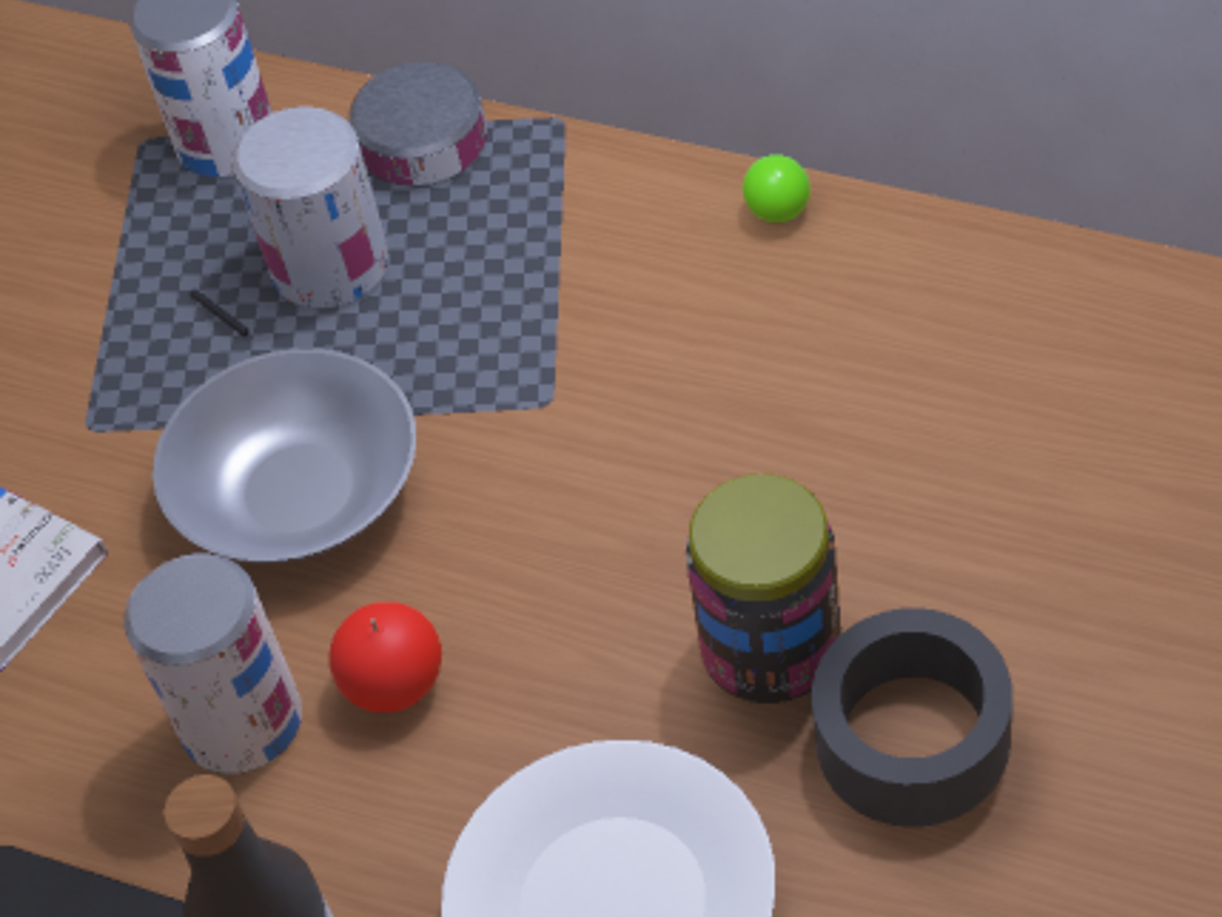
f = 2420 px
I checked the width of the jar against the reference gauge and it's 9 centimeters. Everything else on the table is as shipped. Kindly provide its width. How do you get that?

Physical size = 9.0 cm (your figure)
So the width is 9.0 cm.
